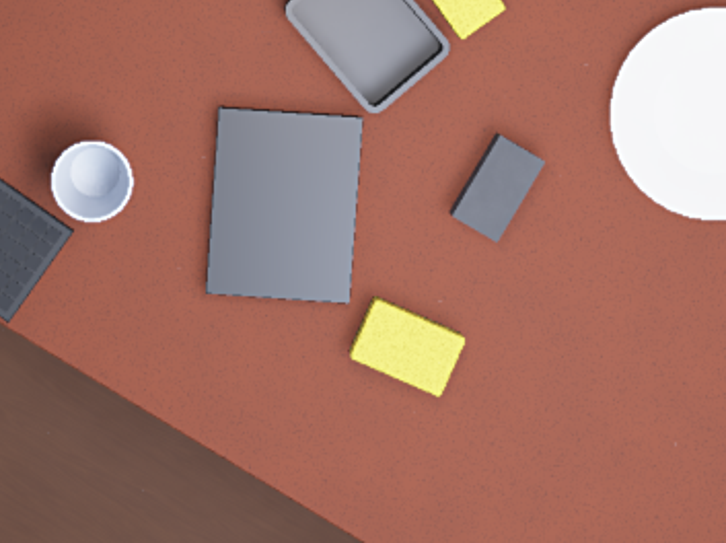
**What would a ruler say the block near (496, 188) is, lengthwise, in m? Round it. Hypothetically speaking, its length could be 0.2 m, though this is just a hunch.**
0.1 m

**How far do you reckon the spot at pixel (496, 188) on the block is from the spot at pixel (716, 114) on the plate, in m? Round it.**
0.3 m

